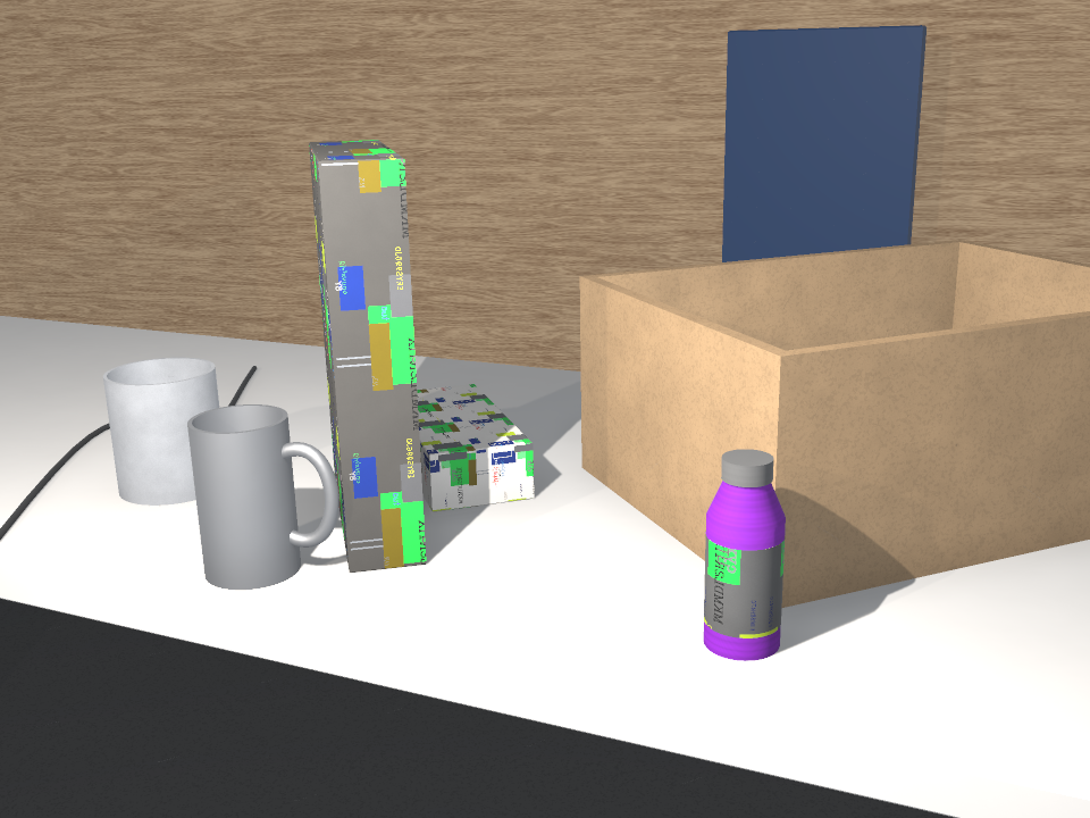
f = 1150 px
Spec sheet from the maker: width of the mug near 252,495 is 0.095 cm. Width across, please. About 0.095 metres, going by the photo. Is 0.095 cm a typo?
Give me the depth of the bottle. 0.668 metres.
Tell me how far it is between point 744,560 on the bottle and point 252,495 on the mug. 0.331 metres.
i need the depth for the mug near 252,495 0.775 metres.
